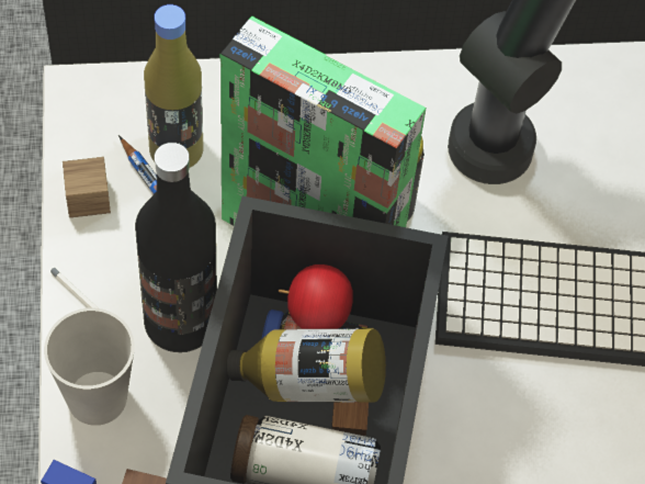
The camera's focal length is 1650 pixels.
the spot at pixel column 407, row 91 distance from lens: 6.1 ft.
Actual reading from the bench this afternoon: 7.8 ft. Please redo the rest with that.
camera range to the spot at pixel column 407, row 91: 7.8 ft.
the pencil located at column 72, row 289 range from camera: 7.1 ft.
